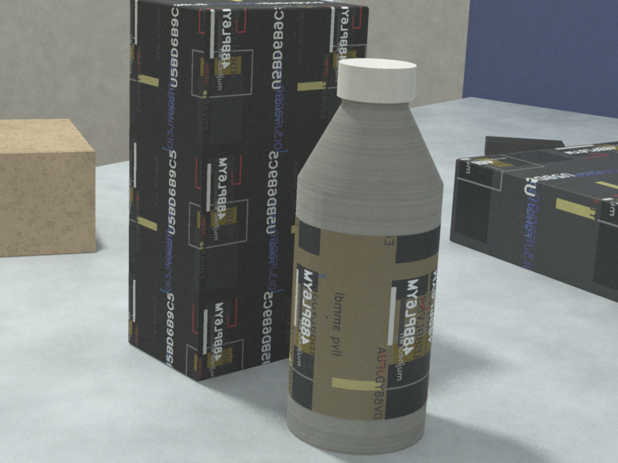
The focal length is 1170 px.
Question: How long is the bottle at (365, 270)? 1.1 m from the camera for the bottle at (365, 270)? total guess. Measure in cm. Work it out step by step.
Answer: Depth ≈ 45.6 cm
Edge pixels: (356, 455), (376, 59)
Span in pixels = √((376 - 356)² + (455 - 59)²) = 397 px
Physical span = depth · span in pixels / focal length = 45.6 · 397 / 1170 = 15.5 cm
